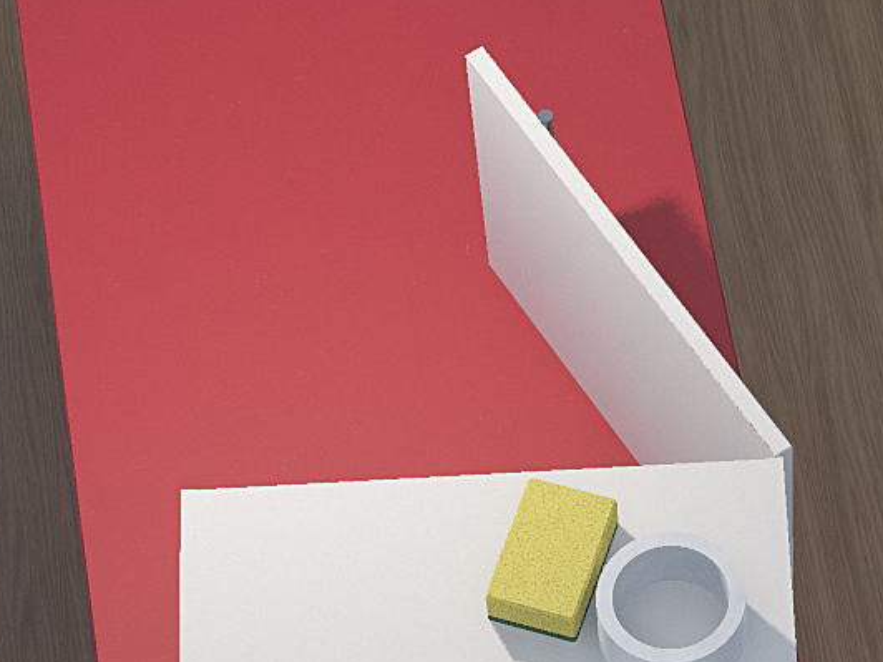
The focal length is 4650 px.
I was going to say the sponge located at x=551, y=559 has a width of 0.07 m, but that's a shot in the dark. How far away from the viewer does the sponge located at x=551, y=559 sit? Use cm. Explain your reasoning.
Actual size ≈ 6.5 cm
Edge pixels: (505, 543), (597, 576)
Apparent size = sqrt((597 - 505)^2 + (576 - 543)^2) = 98 px
Distance from the camera = focal length * actual size / apparent size = 4650 * 6.5 / 98 = 308.4 cm
